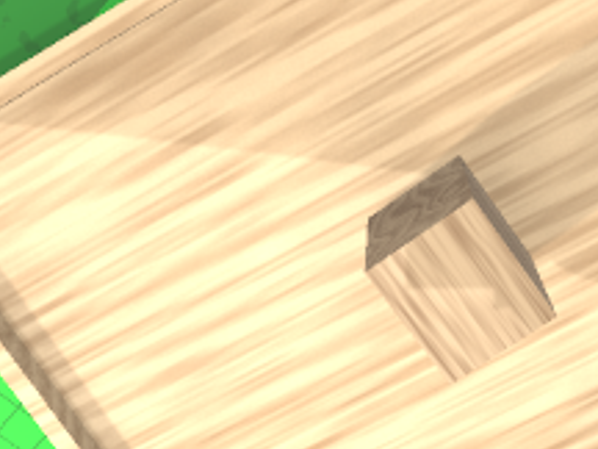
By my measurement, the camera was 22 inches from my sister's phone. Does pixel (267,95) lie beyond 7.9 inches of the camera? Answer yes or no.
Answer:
yes
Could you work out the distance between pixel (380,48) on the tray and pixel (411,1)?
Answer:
0.6 inches
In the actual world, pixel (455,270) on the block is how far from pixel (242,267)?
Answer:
2.9 inches
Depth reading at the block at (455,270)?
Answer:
9 inches
